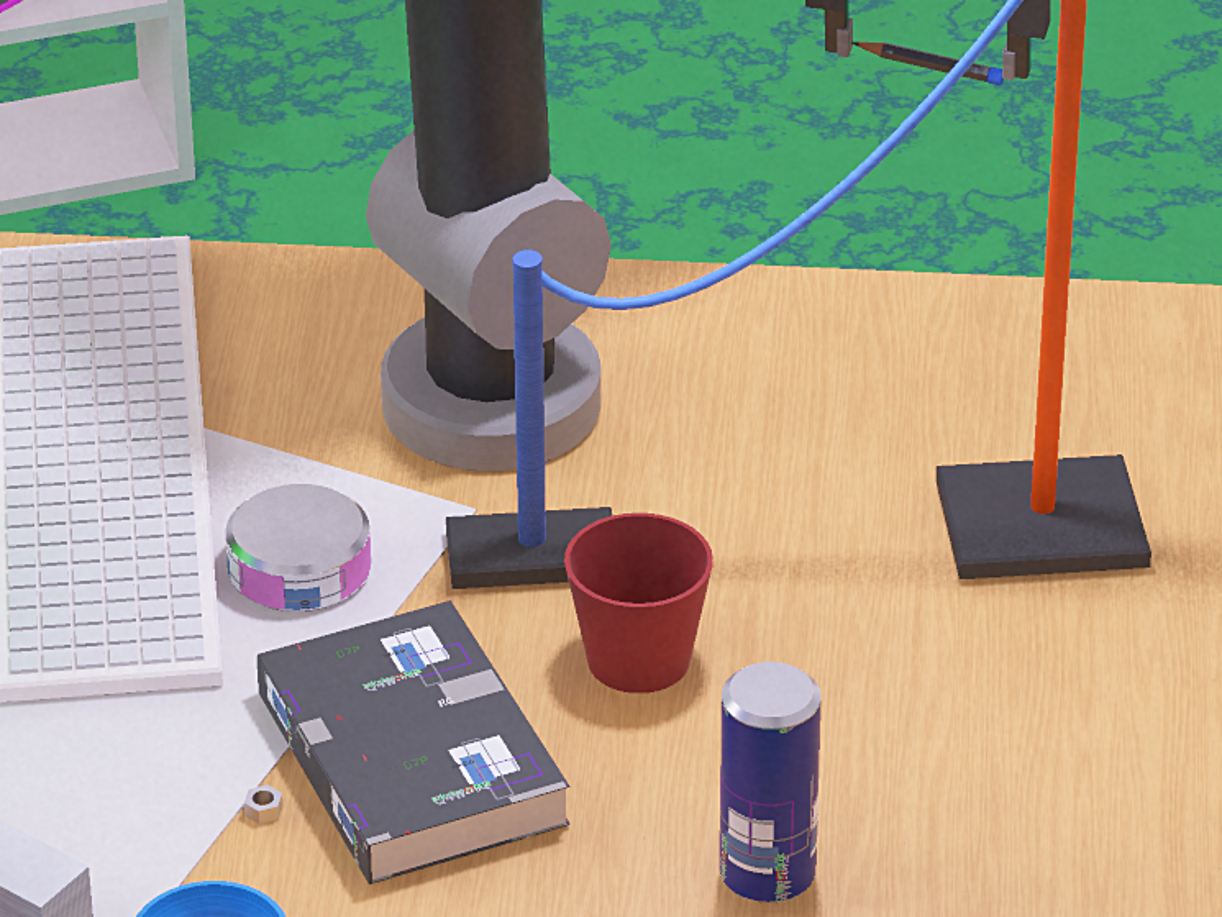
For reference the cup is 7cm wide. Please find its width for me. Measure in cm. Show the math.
Physical size ≈ 7.0 cm (given)
No estimate is needed, so the answer is 7.0 cm.
